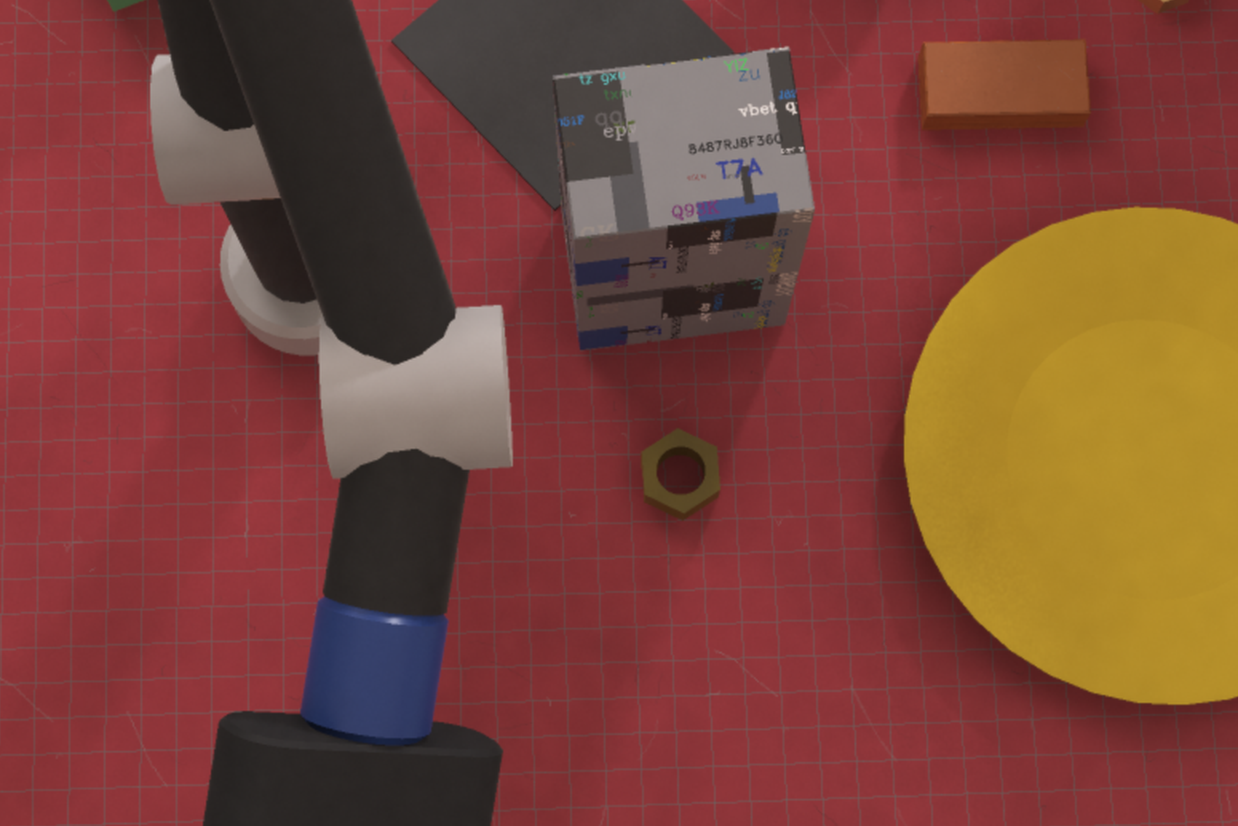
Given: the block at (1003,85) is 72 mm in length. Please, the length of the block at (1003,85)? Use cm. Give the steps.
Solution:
True size = 7.2 cm (as stated)
Answer: 7.2 cm
